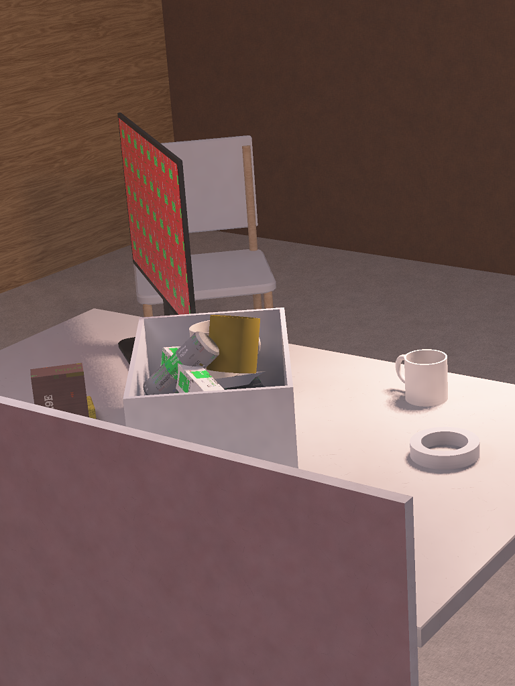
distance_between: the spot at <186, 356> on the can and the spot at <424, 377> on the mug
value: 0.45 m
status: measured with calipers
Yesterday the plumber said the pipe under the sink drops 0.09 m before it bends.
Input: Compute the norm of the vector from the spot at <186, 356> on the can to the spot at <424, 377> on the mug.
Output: 0.45 m
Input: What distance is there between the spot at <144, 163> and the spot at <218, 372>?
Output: around 0.51 m
